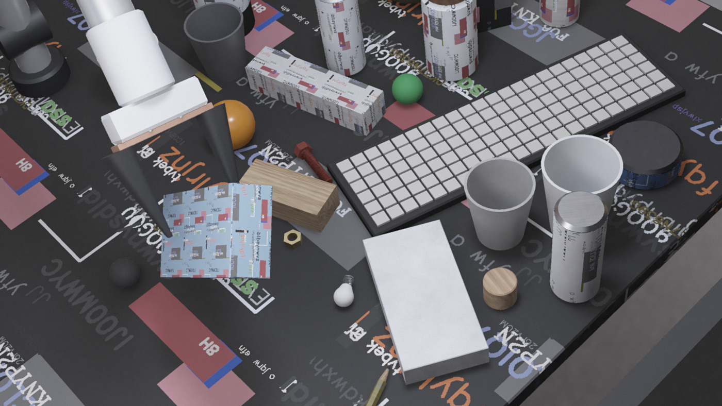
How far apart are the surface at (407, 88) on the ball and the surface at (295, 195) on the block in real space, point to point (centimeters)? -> Estimated: 21 cm.
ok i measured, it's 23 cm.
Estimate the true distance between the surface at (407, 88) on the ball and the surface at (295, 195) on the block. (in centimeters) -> Straight line: 23 cm.
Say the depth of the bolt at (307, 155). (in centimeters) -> It's 138.7 cm away.
